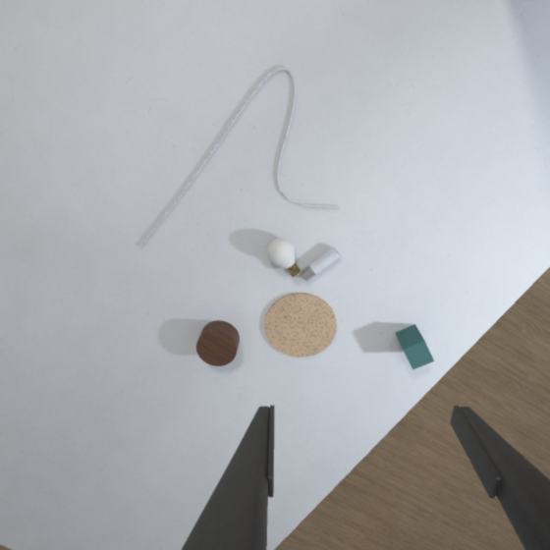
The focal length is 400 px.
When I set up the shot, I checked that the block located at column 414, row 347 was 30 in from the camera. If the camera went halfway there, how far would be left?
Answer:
15 in
